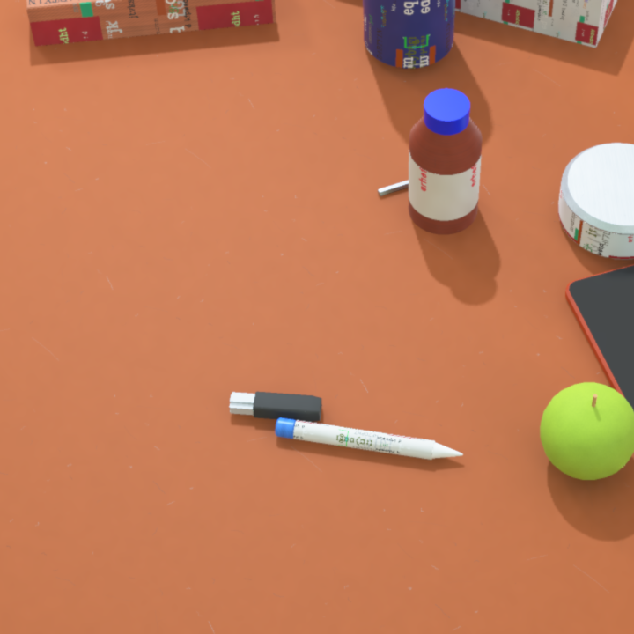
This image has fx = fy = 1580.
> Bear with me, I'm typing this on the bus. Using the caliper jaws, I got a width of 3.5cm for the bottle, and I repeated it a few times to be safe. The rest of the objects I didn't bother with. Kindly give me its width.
3.5cm.
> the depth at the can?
79.2cm.
